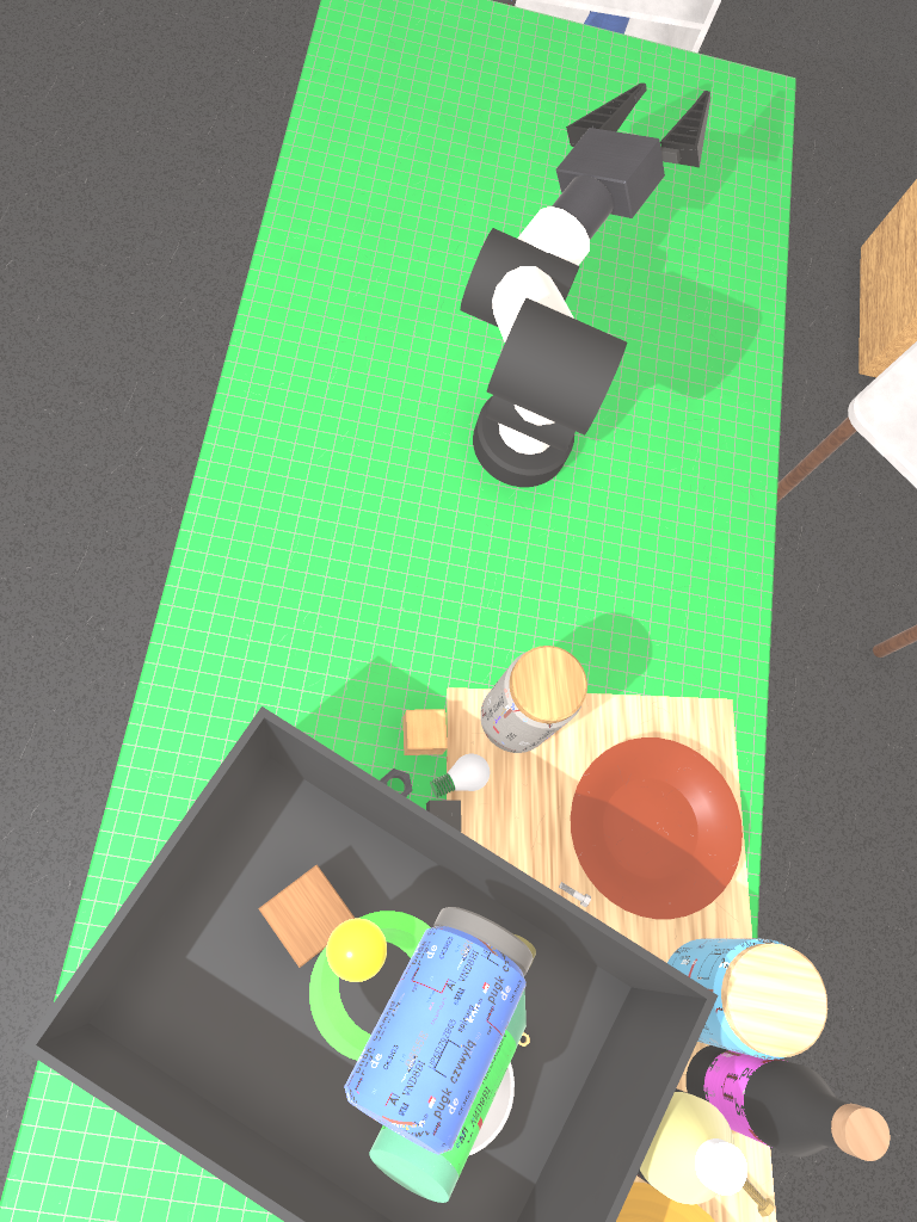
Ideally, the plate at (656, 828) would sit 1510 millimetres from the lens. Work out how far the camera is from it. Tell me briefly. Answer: The plate at (656, 828) sits 890 millimetres from the camera.
